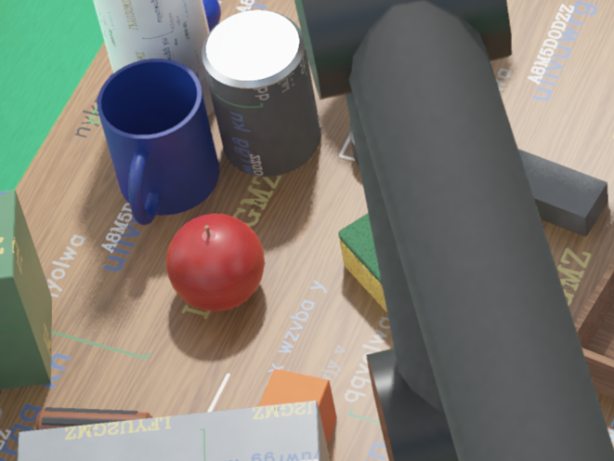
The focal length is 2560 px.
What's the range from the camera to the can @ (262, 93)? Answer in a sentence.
The scene depth at the can @ (262, 93) is 1.82 m.

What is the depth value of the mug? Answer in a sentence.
The mug is at a depth of 1.83 m.

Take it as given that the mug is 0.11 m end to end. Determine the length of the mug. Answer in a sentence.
The overall length of the mug works out to 0.11 m.

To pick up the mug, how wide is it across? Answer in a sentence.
The span of the mug from edge to edge is 0.07 m.

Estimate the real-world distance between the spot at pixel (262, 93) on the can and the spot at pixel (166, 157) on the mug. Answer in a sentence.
Measured point to point, the spot at pixel (262, 93) on the can and the spot at pixel (166, 157) on the mug are 0.08 m apart.

